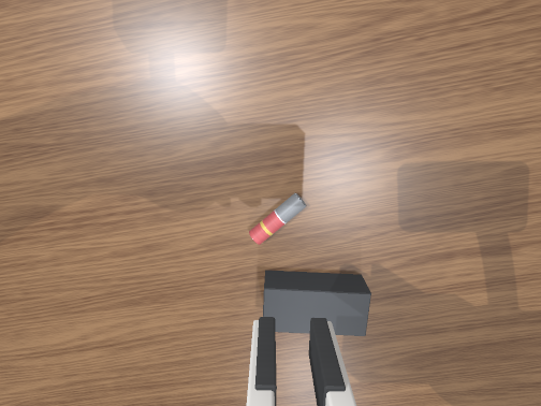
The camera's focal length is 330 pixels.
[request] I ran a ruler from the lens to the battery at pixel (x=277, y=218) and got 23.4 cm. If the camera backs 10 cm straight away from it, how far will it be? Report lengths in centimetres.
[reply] That would be 33.4 cm.
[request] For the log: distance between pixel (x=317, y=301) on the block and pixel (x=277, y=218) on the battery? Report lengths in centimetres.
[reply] I get 6.5 cm.
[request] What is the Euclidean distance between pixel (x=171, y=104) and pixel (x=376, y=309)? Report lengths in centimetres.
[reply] 22.3 cm
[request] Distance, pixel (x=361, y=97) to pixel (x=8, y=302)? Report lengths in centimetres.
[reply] I get 32.5 cm.
